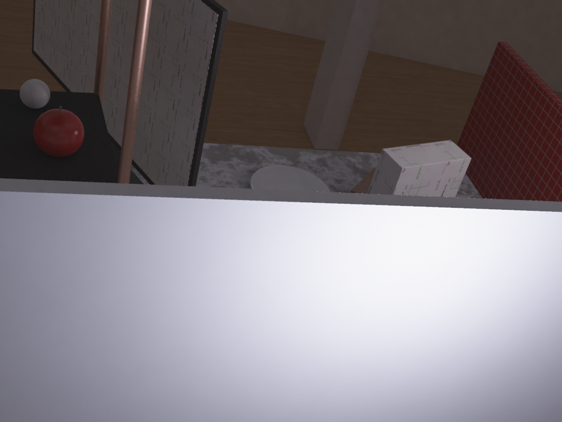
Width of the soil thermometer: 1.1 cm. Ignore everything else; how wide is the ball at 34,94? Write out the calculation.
Distance ≈ 108.5 cm
Opposite edges: (19, 94), (49, 94)
Span in the image = 49 - 19 = 30 px
Focal length ≈ 800 px
Real span = distance · span in the image / focal length = 108.5 · 30 / 800 = 4.1 cm
